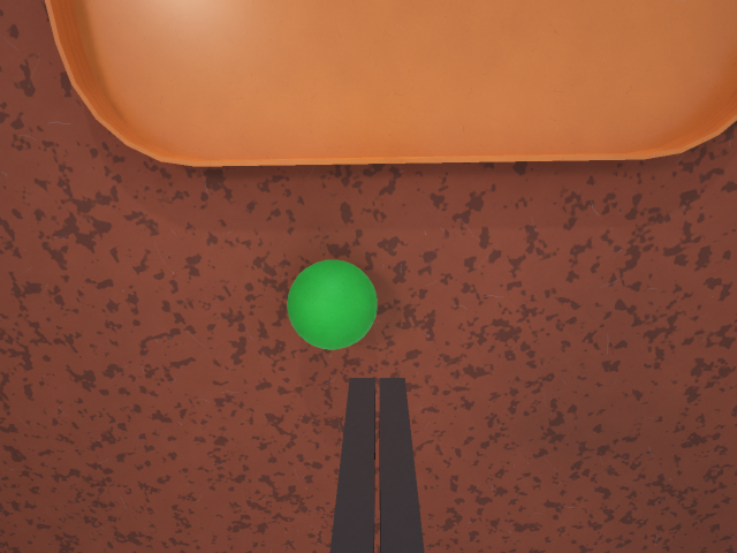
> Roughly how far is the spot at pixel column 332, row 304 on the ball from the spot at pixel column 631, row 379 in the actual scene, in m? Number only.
0.181
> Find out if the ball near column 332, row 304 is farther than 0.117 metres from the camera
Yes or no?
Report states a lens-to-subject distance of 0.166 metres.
Yes.
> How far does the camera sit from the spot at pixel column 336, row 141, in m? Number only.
0.18
